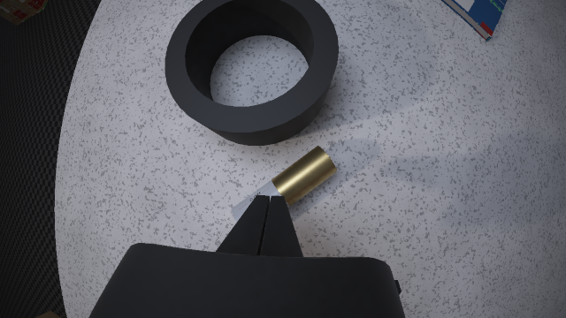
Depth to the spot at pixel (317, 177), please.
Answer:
150 mm
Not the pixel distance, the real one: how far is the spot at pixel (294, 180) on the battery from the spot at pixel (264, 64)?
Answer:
92 mm
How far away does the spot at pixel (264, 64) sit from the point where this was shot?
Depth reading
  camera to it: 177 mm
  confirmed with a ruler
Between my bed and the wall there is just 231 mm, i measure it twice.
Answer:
177 mm
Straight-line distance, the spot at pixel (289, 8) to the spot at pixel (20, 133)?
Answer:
1917 mm
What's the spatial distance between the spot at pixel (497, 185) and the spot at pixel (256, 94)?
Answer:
214 mm
